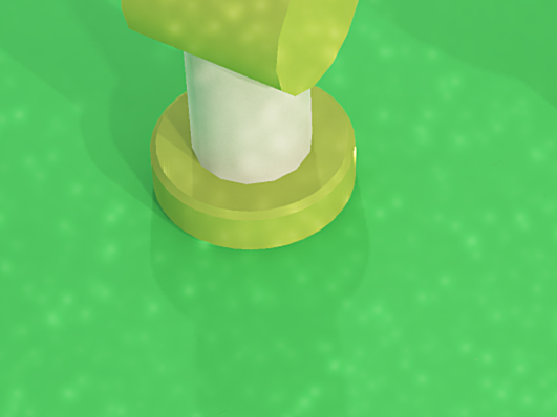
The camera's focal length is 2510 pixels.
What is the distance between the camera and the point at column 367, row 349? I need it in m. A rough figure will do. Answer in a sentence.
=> The camera is separated from the point at column 367, row 349 by 1.5 m.
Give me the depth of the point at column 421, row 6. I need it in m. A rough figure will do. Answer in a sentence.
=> Seen from the camera, the point at column 421, row 6 lies at a depth of 1.7 m.
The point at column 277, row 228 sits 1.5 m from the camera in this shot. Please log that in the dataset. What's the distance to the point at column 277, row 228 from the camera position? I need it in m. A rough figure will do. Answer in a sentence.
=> The point at column 277, row 228 sits 1.5 m from the camera.
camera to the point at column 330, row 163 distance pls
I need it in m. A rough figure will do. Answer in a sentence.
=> Along the camera's viewing axis, the point at column 330, row 163 is 1.5 m out.
